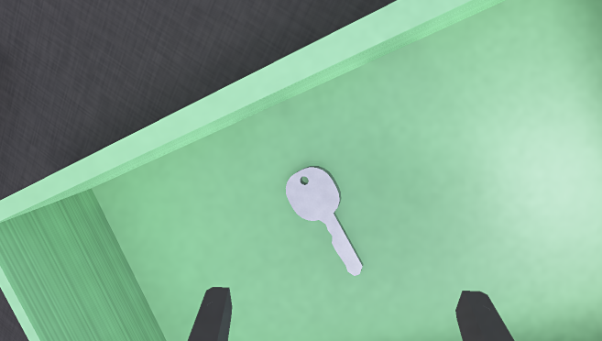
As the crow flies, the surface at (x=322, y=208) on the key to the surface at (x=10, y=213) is 13 cm.
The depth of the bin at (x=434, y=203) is 18 cm.
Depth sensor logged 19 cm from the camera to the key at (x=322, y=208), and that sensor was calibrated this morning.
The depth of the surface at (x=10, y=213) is 17 cm.
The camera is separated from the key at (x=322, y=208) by 19 cm.
